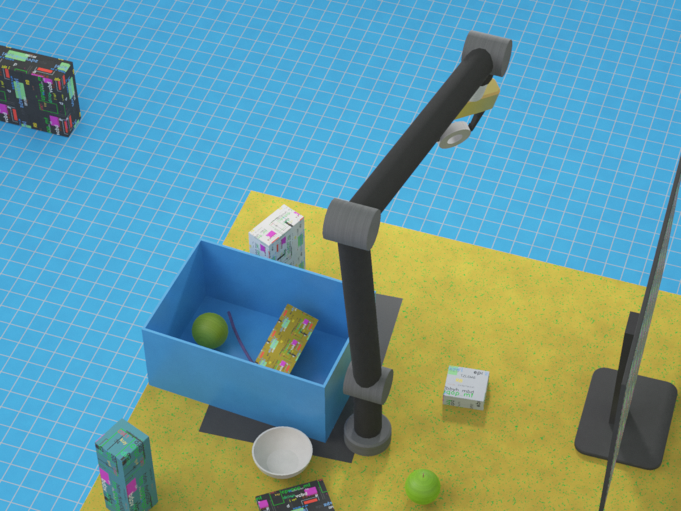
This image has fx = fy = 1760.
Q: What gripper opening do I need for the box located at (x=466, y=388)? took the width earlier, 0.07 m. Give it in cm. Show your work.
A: Actual size = 7.0 cm (as stated)
No estimate is needed, so the answer is 7.0 cm.
